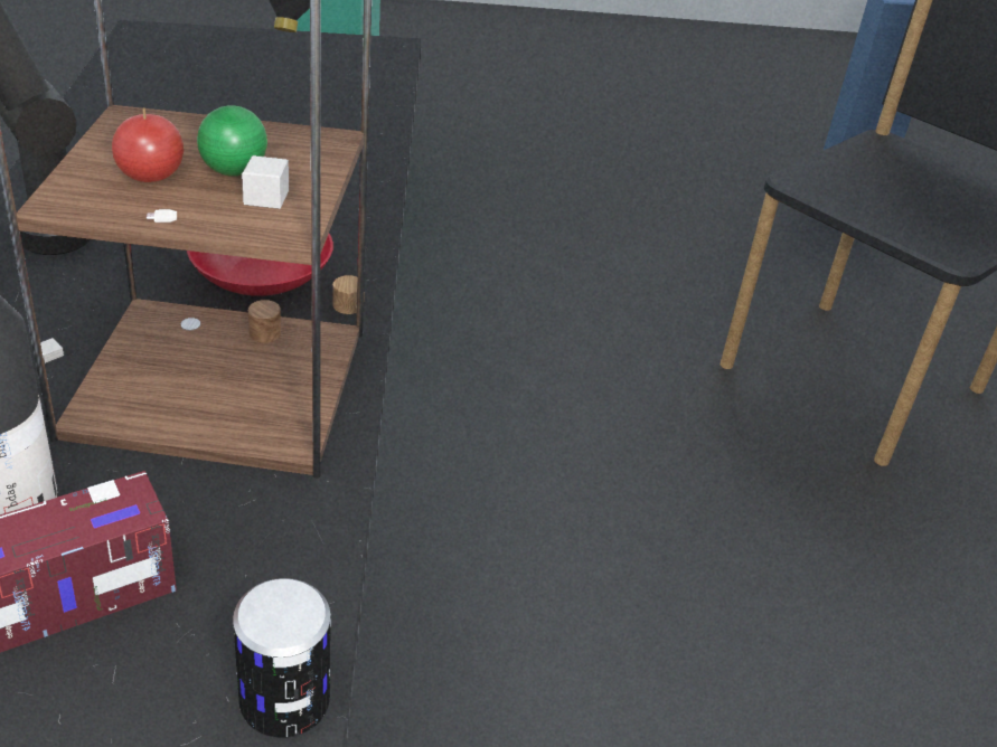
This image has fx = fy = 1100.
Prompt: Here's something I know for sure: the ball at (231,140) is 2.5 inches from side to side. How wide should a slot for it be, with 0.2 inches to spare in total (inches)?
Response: 2.7

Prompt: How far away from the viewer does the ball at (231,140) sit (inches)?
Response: 40.6

